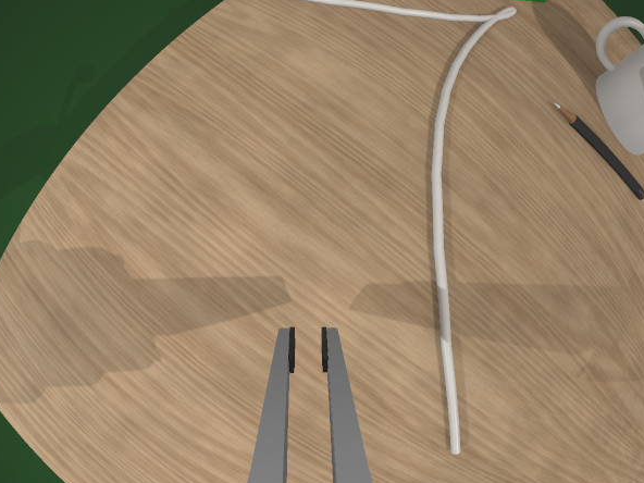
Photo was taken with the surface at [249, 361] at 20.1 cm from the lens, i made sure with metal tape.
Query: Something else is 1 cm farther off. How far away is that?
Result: 21.1 cm
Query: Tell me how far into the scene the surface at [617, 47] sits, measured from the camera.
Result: 30.9 cm
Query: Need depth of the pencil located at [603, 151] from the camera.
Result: 25.3 cm
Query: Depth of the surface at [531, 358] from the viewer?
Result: 22.2 cm
